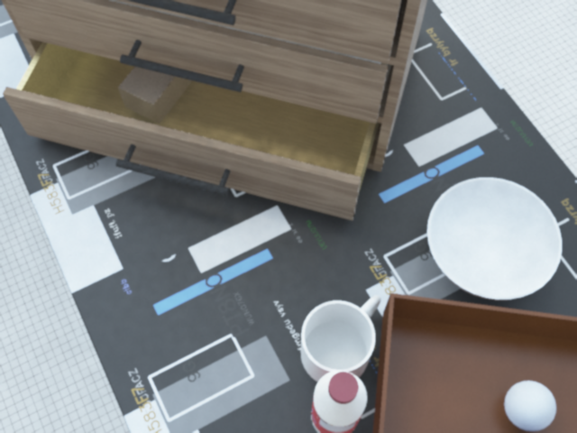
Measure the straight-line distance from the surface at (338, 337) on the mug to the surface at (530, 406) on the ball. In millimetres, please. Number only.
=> 237
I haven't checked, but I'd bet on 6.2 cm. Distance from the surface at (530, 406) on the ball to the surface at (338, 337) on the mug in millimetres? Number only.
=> 237
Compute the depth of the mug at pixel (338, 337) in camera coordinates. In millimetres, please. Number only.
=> 892
